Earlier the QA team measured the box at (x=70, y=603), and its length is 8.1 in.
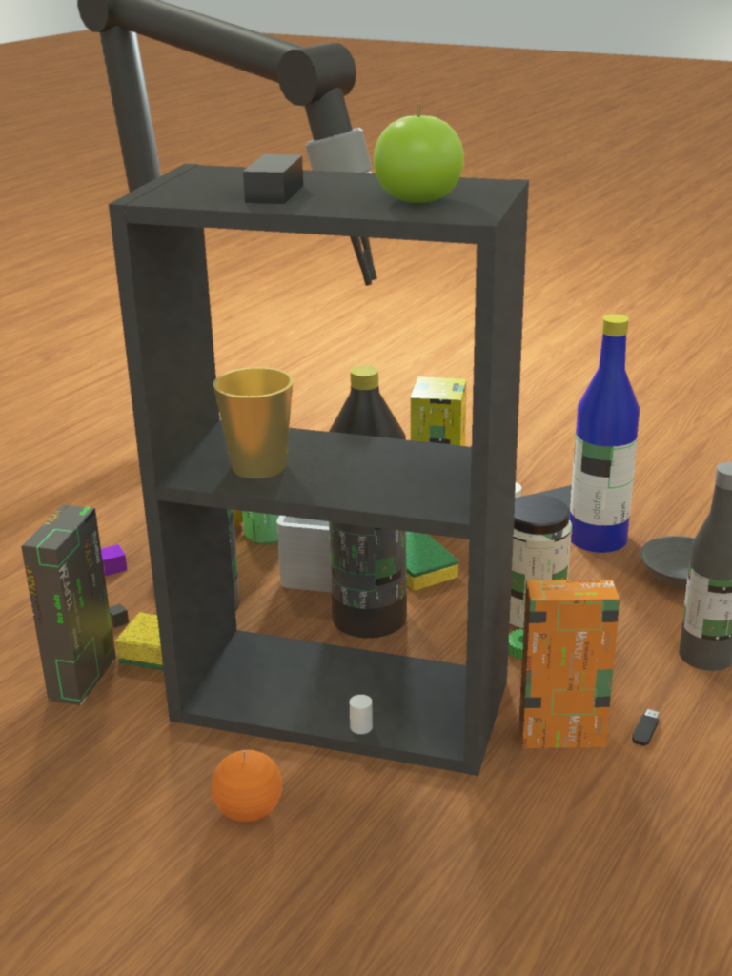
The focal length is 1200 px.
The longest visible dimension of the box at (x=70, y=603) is 8.1 in.
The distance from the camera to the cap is 46.7 in.
